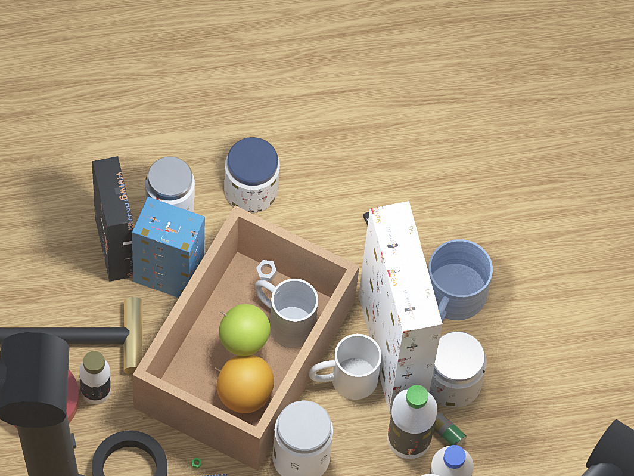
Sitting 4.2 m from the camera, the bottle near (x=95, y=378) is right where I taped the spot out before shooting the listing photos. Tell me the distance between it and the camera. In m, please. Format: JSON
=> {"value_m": 4.2}
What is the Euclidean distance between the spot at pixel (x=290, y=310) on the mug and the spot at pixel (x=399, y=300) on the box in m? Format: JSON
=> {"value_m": 0.3}
